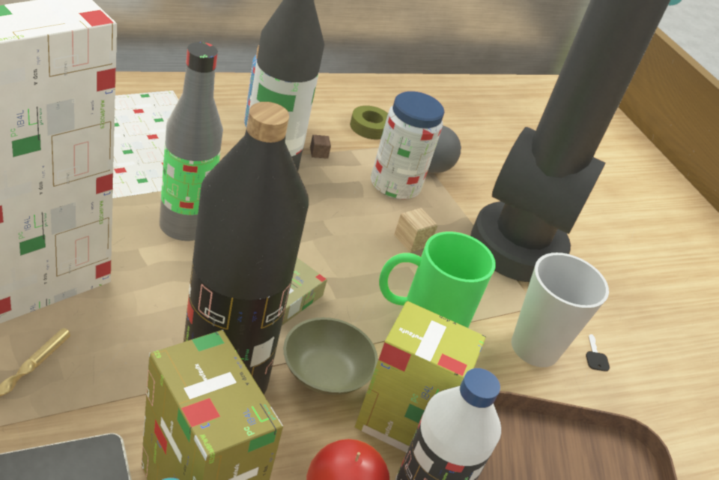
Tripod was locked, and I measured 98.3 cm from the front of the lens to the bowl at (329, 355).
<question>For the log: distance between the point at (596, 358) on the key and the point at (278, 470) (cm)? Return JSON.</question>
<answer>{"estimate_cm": 46.6}</answer>
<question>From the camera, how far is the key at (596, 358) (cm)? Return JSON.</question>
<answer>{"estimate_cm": 108.4}</answer>
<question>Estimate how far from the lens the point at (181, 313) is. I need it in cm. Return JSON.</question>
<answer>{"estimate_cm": 98.9}</answer>
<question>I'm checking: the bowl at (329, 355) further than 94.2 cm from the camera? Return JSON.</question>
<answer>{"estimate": true}</answer>
